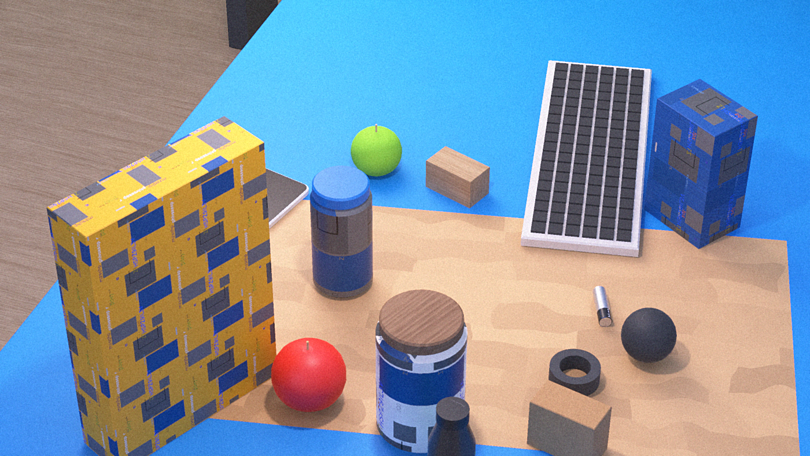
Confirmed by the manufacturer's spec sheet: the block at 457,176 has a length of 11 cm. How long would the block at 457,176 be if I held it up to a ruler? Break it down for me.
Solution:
Actual size = 11.0 cm (your figure)
There's nothing to calculate: the length is 11.0 cm.
